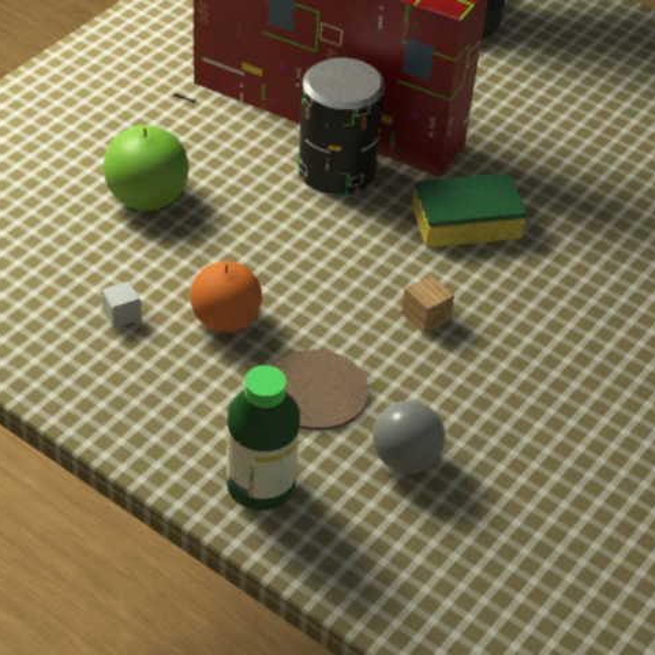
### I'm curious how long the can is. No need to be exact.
13 cm.

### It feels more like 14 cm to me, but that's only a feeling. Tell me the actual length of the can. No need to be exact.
13 cm.

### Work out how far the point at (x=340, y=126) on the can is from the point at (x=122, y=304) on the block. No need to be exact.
26 cm.

